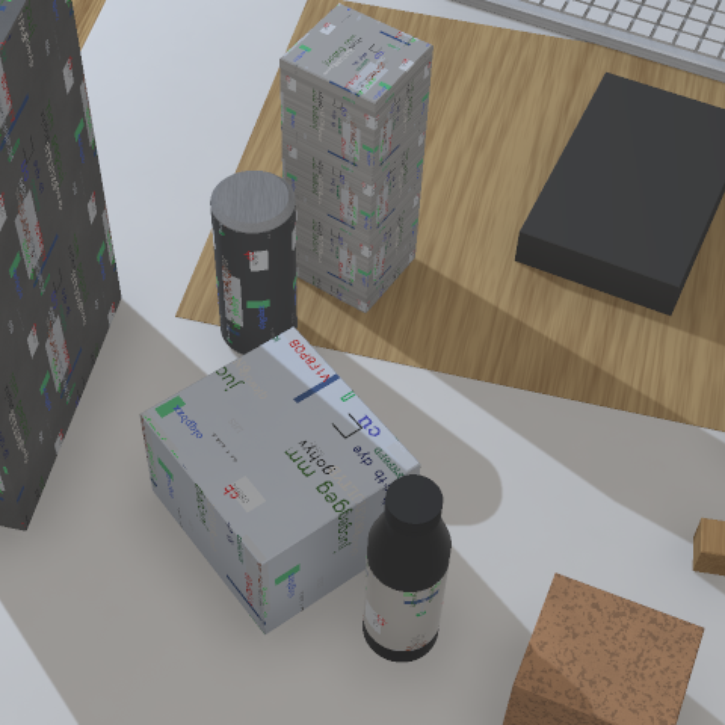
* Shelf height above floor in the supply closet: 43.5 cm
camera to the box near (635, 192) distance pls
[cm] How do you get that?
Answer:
Physical size ≈ 11.9 cm
Endpoints: (560, 157), (711, 222)
Size in pixels = √((711 - 560)² + (222 - 157)²) = 164 px
Focal length ≈ 1420 px
Depth = focal length × physical size / size in pixels = 1420 × 11.9 / 164 = 103.0 cm
